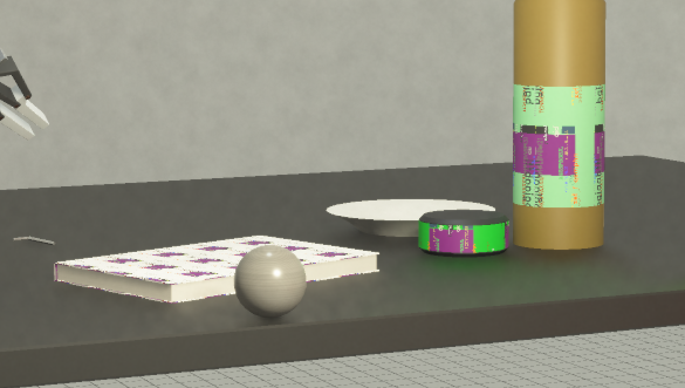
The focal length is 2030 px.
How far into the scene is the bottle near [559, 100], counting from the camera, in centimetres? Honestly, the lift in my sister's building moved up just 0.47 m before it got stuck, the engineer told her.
Approximately 191 centimetres.
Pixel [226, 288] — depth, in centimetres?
Close to 169 centimetres.
